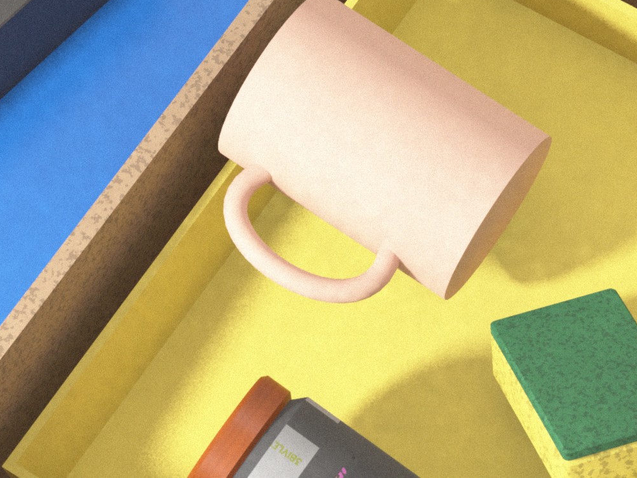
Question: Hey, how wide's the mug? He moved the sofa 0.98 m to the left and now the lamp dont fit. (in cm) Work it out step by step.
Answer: Distance from the camera ≈ 138.7 cm
Edge pixels: (236, 96), (486, 256)
Size in the image = √((486 - 236)² + (256 - 96)²) = 297 px
Focal length ≈ 3360 px
Real size = distance from the camera × size in the image / focal length = 138.7 × 297 / 3360 = 12.3 cm
